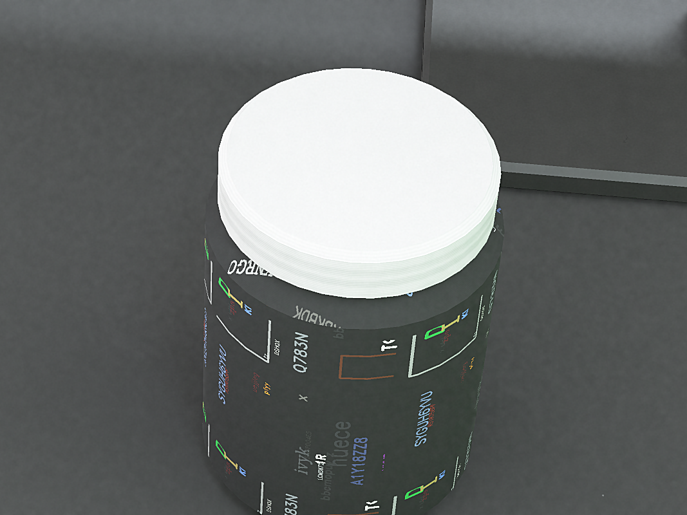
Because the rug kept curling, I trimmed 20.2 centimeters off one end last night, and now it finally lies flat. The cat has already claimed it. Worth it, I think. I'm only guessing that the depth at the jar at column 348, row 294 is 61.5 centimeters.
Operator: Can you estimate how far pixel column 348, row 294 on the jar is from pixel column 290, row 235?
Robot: About 1.8 centimeters
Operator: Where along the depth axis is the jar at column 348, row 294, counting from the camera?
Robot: About 45.9 centimeters
